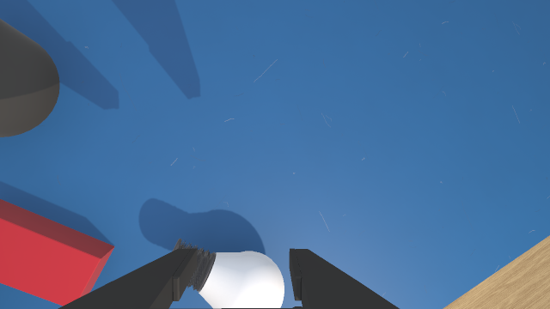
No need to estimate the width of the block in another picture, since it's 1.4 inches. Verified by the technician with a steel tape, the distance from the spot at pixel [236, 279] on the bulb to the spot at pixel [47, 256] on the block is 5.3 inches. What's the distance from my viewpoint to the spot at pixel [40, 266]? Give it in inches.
The distance from the camera to the spot at pixel [40, 266] is 8.3 inches.

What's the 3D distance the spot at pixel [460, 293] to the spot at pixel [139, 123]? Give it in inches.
The segment joining the spot at pixel [460, 293] and the spot at pixel [139, 123] has a length of 14.3 inches.

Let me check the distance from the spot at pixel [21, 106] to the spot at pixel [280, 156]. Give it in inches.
As the crow flies, the spot at pixel [21, 106] to the spot at pixel [280, 156] is 7.8 inches.

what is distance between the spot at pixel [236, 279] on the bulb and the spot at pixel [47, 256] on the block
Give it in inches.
Measured point to point, the spot at pixel [236, 279] on the bulb and the spot at pixel [47, 256] on the block are 5.3 inches apart.

